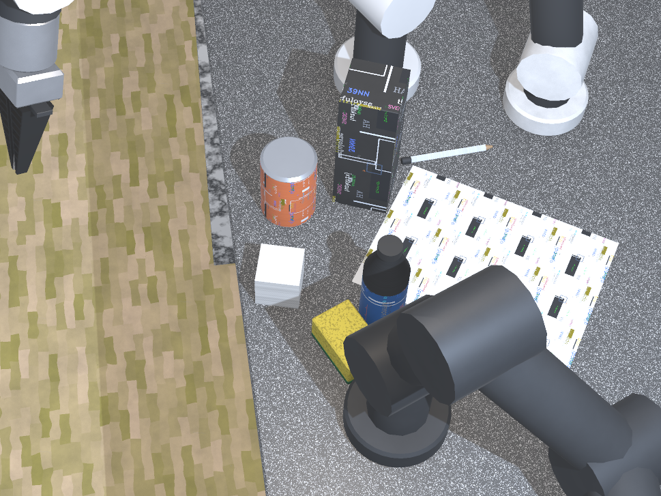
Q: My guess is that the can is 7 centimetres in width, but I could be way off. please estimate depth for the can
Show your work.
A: True span ≈ 7.1 cm
Edges: (260, 181), (316, 181)
Apparent span = 316 - 260 = 56 px
Focal length ≈ 1260 px
Distance from the camera = focal length × true span / apparent span = 1260 × 7.1 / 56 = 159.8 cm
